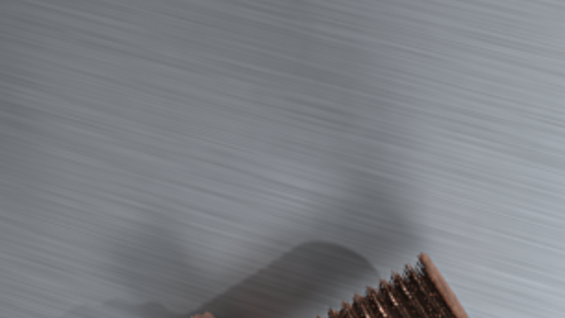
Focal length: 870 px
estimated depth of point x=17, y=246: 8.8 in
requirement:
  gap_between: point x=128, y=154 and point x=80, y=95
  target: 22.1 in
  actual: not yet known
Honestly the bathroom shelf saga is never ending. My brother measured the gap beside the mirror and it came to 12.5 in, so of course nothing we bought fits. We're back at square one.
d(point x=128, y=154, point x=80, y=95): 0.8 in
